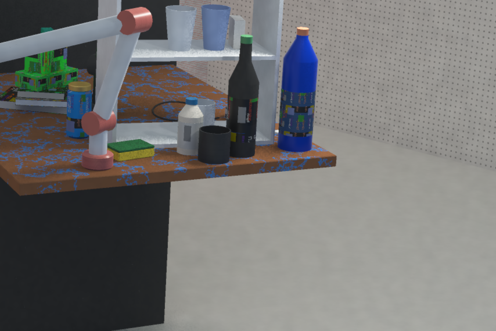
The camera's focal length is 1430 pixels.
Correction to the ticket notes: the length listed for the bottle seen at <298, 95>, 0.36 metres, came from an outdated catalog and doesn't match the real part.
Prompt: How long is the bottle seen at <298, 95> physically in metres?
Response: roughly 0.31 metres

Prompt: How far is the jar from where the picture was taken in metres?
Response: roughly 3.6 metres

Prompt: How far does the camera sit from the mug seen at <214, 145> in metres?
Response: roughly 3.47 metres

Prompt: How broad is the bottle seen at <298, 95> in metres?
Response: roughly 0.09 metres

